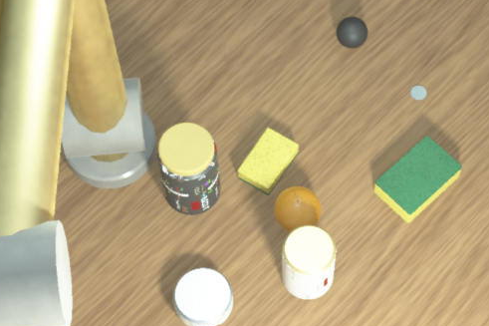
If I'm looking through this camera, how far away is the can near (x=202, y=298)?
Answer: ~1.84 metres
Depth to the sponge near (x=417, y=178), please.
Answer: ~1.92 metres
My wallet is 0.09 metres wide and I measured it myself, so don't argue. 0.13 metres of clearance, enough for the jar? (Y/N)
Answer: Y
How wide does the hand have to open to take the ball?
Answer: ~0.05 metres
